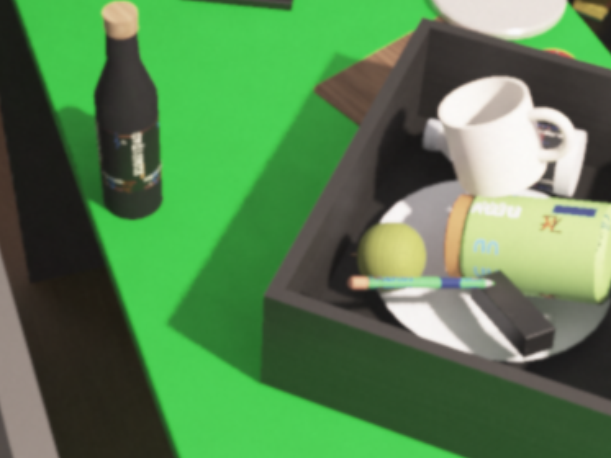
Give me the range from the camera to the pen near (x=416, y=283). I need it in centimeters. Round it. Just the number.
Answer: 108
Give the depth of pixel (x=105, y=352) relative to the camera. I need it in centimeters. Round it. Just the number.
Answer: 220
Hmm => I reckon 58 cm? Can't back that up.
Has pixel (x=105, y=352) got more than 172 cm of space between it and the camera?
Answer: Yes
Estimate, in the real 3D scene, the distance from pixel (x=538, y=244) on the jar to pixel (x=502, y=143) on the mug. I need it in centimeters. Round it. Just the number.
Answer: 9
